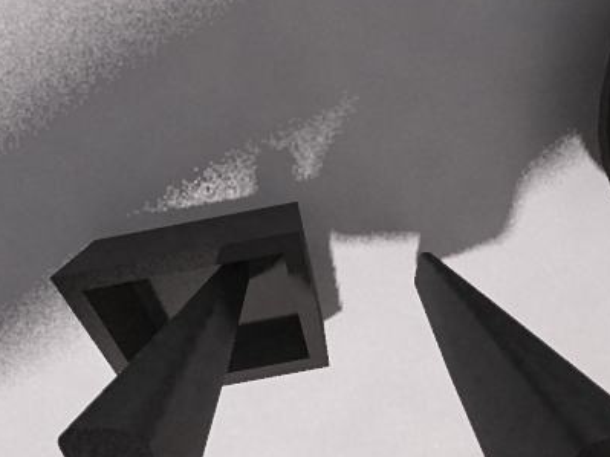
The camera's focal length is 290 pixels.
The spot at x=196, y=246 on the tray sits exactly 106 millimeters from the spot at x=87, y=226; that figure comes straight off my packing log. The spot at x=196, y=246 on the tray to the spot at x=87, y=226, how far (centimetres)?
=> I get 10.6 centimetres.
